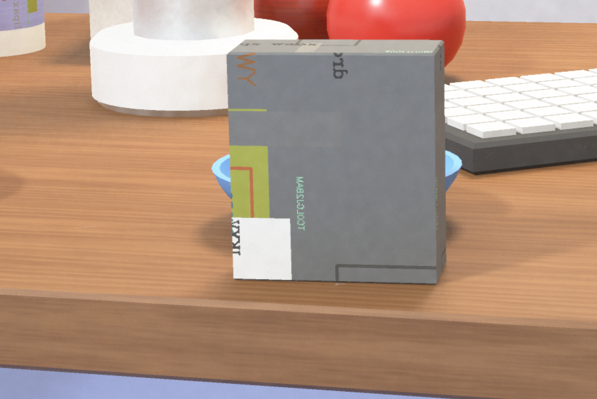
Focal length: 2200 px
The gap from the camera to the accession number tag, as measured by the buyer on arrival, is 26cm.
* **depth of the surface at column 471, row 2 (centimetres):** 356
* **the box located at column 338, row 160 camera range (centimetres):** 77
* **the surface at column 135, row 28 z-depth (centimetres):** 111
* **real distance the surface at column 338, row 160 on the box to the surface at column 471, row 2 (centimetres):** 282
